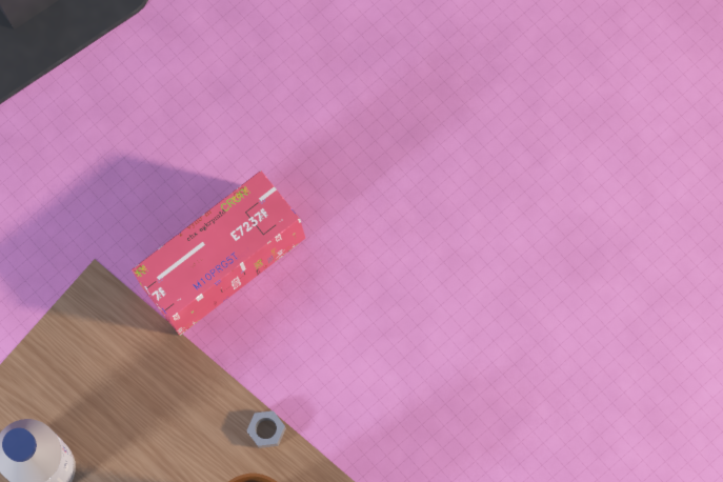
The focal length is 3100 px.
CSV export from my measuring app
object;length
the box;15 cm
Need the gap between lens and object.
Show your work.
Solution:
Real size ≈ 15.0 cm, as given
Edge pixels: (155, 302), (286, 201)
Size in pixels = √((286 - 155)² + (302 - 201)²) = 165 px
Distance from the camera = focal length × real size / size in pixels = 3100 × 15.0 / 165 = 281.8 cm
